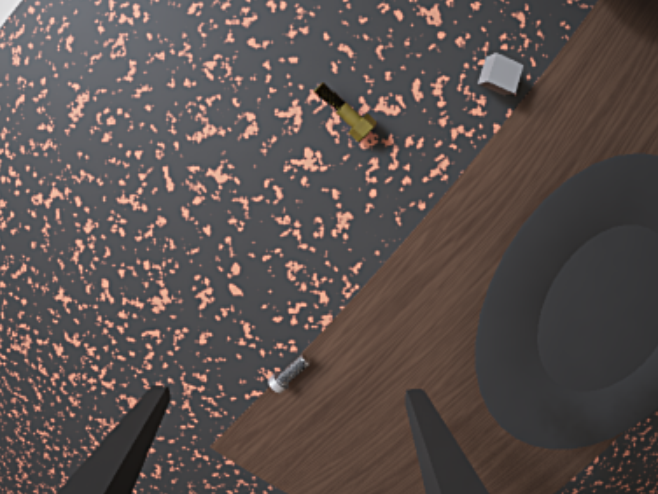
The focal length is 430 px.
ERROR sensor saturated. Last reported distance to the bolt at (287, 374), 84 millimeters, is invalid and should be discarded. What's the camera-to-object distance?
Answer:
249 millimeters
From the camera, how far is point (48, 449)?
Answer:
294 millimeters
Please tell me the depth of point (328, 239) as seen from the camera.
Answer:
236 millimeters
